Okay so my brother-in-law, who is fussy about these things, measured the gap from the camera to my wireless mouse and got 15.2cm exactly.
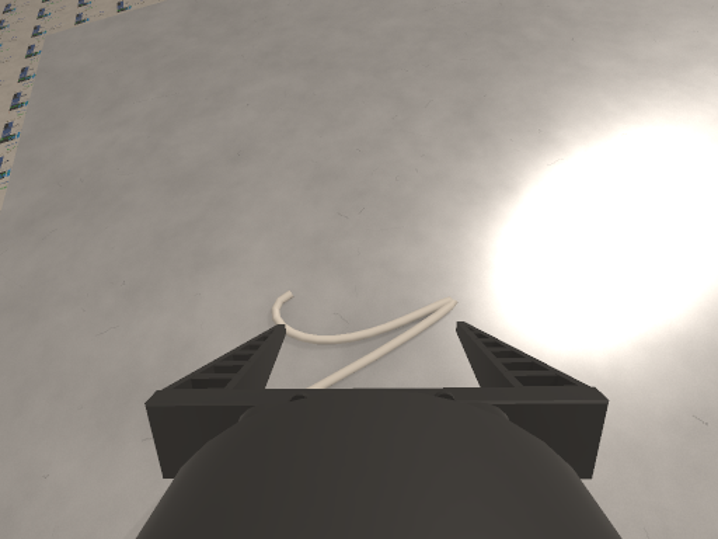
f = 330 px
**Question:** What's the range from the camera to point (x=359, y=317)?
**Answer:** about 22.3cm

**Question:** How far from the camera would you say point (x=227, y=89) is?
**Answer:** about 37.5cm

